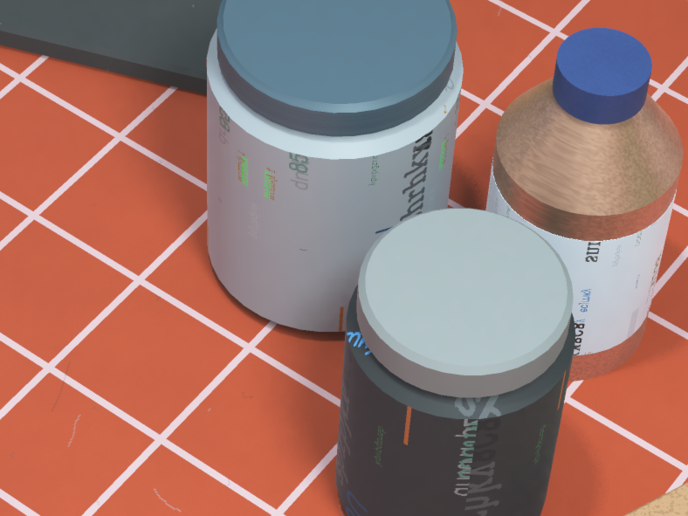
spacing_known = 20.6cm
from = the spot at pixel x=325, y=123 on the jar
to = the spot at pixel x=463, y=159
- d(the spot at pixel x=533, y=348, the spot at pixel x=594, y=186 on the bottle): 11cm
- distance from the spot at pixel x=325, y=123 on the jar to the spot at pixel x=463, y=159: 20.6cm
